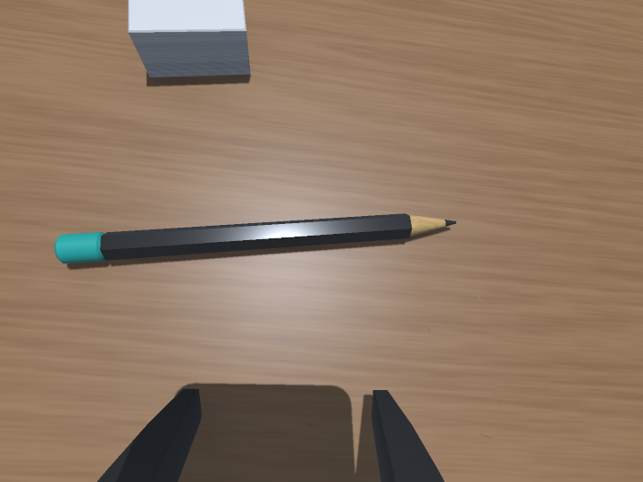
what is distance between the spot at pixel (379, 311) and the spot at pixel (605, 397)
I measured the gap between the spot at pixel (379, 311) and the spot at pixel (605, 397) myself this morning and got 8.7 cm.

8.7 cm

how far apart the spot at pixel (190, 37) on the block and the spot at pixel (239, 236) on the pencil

7.3 cm

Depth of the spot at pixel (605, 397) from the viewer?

13.2 cm

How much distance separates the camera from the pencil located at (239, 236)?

12.2 cm

